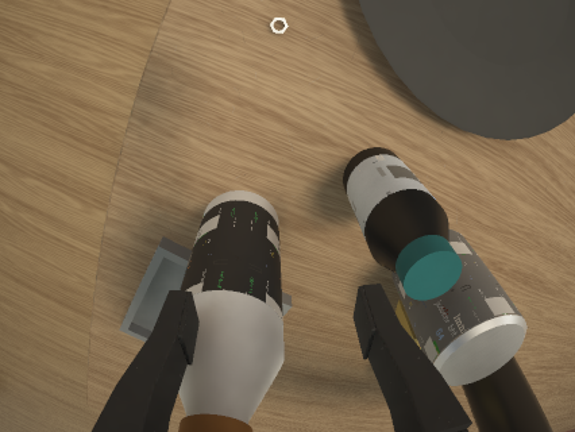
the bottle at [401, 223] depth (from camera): 0.163 m
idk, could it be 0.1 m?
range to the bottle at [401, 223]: 0.163 m
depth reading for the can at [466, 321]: 0.188 m
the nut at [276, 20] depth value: 0.187 m
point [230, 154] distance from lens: 0.232 m
